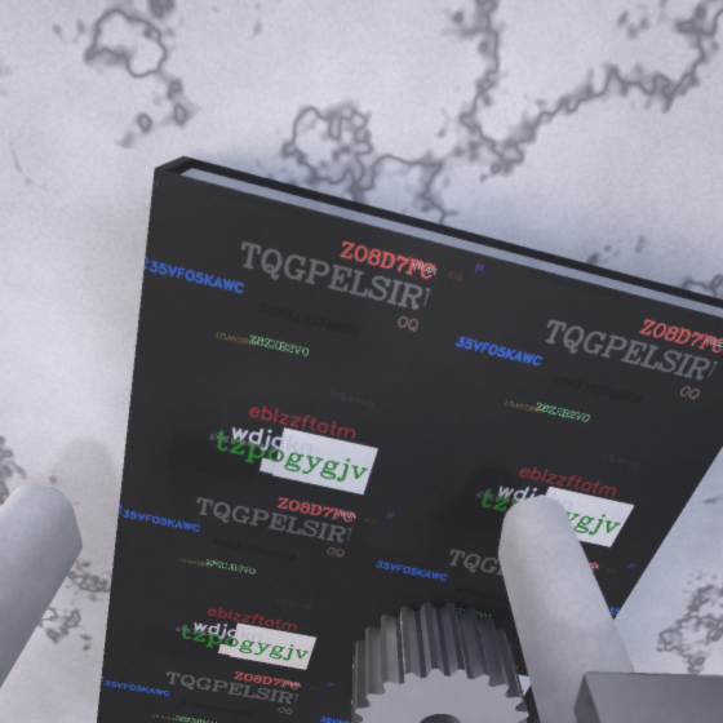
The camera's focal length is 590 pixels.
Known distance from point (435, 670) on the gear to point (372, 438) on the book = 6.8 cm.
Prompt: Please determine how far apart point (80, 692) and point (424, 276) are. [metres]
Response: 0.226

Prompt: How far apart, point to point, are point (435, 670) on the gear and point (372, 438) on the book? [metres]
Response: 0.068

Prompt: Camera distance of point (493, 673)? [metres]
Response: 0.17

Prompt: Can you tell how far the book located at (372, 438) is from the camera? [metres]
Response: 0.158

